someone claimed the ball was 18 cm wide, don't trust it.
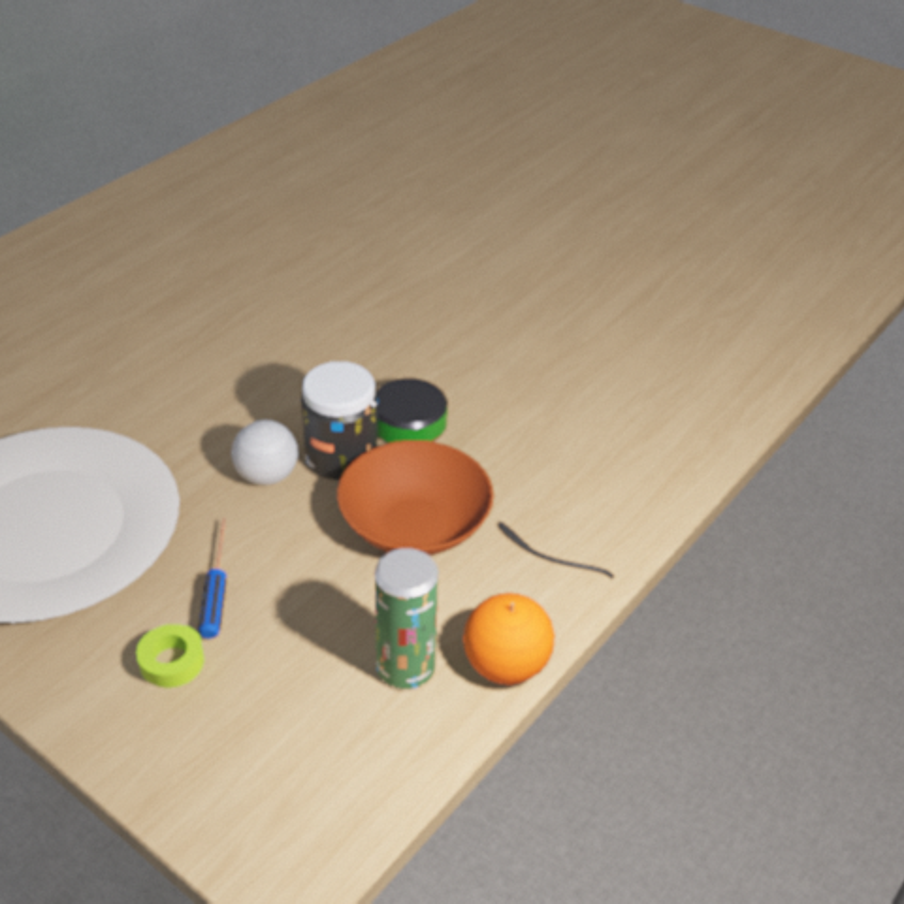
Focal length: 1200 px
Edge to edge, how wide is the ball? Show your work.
Distance from the camera ~ 121.5 cm
Endpoints: (242, 430), (287, 475)
Size in pixels = sqrt((287 - 242)**2 + (475 - 430)**2) = 64 px
Physical size = distance from the camera * size in pixels / focal length = 121.5 * 64 / 1200 = 6.5 cm
